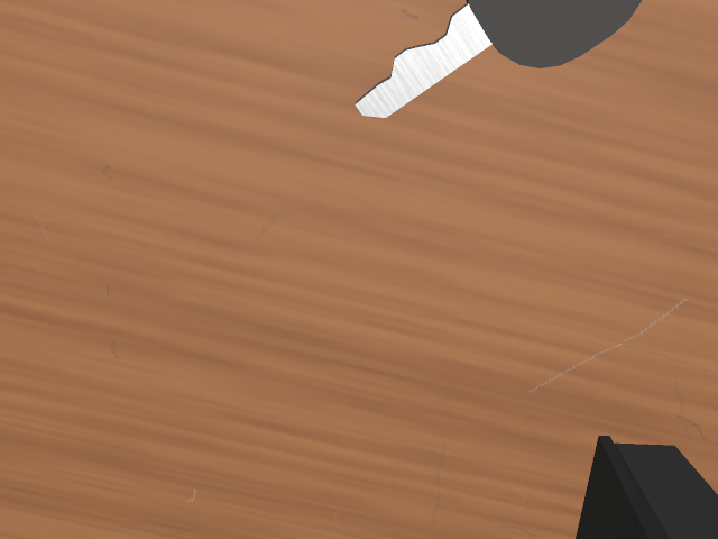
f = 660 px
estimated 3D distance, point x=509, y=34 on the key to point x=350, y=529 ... 12 cm
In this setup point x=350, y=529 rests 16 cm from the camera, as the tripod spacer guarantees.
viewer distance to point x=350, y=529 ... 16 cm
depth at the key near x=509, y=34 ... 11 cm
